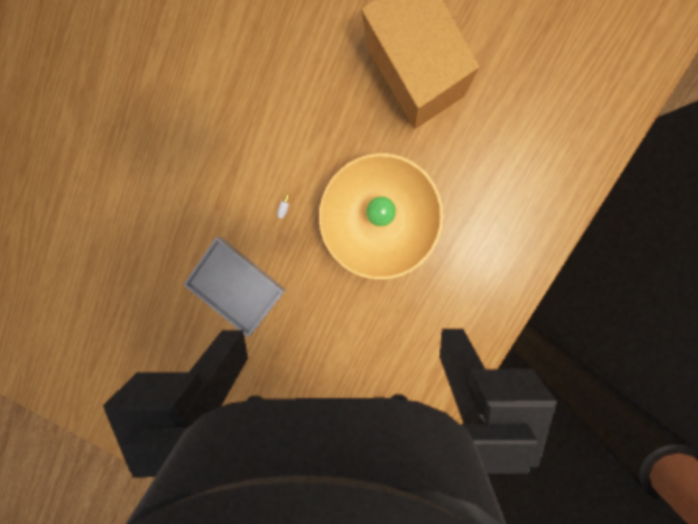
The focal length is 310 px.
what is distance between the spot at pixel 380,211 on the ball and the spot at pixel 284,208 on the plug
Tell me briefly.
5.5 inches or so.

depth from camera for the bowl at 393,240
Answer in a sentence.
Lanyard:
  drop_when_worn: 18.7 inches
That's 16.4 inches.

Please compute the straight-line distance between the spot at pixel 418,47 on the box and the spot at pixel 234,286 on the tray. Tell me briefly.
15 inches or so.

